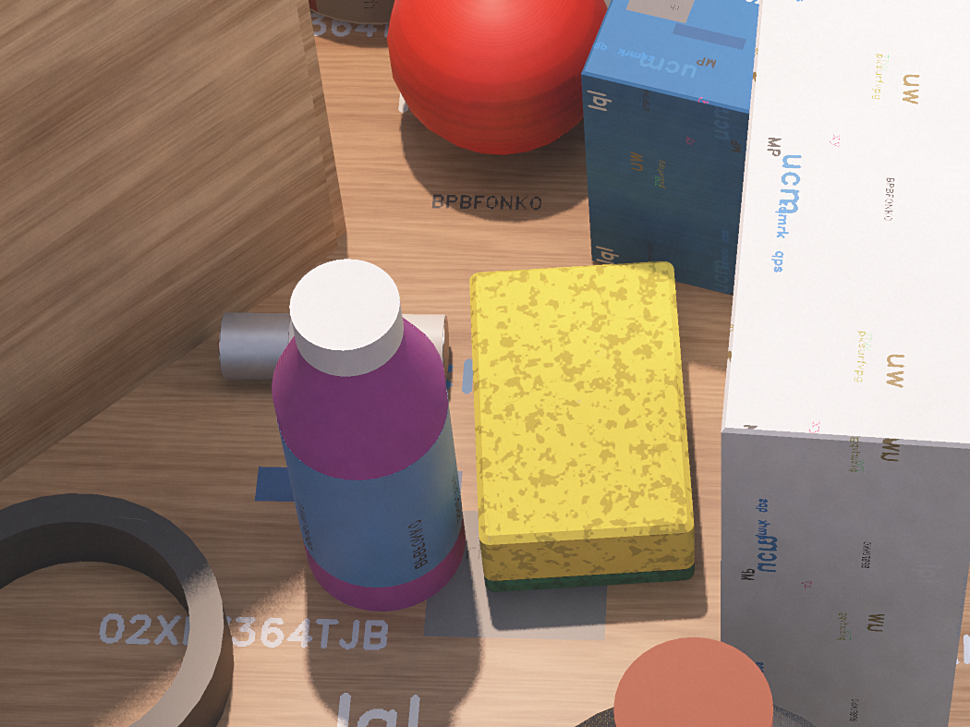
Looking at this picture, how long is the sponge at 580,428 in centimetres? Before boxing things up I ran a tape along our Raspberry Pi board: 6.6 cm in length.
about 10.1 cm

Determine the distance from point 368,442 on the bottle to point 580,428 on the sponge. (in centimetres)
about 9.4 cm

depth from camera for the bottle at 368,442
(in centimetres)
about 89.4 cm

